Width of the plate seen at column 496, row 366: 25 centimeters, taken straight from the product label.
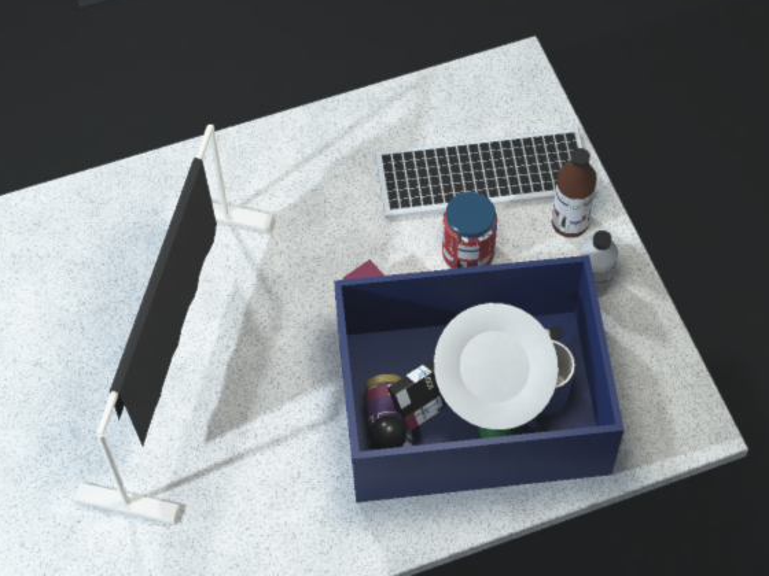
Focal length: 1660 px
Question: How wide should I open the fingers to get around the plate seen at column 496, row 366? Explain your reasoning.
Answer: True size: about 25.0 cm (from the question)
No estimate is needed, so the answer is 25.0 cm.
